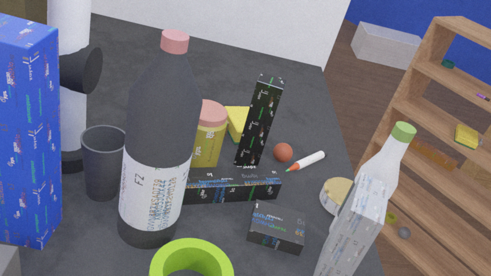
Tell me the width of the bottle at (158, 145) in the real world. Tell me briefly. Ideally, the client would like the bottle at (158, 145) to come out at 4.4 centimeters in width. Close to 8.4 centimeters.
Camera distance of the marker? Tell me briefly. Roughly 83.8 centimeters from the viewpoint.
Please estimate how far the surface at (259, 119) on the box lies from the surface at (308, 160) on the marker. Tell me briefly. roughly 17.1 centimeters
